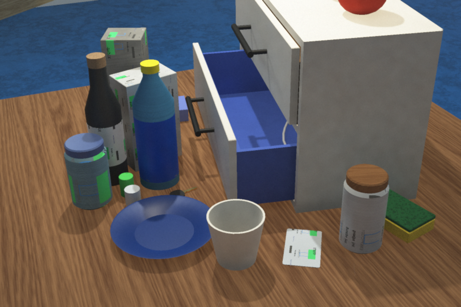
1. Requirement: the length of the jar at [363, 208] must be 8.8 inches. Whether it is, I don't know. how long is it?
5.2 inches
